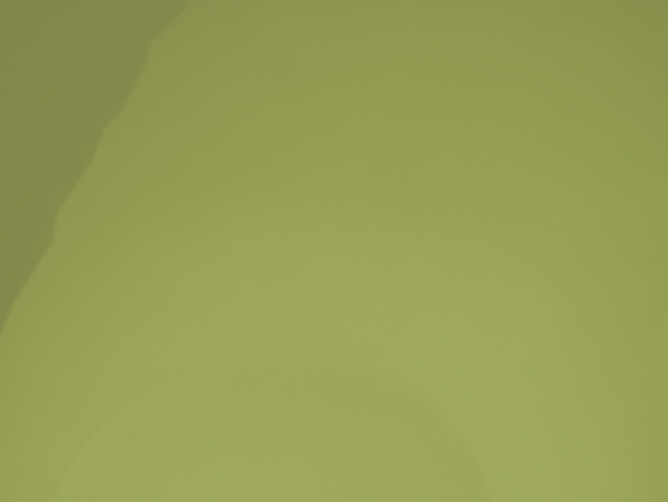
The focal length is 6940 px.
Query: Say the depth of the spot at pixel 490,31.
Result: 78.7 cm
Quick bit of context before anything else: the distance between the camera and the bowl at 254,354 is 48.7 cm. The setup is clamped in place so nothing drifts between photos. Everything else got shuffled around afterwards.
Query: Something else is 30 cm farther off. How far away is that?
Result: 78.7 cm
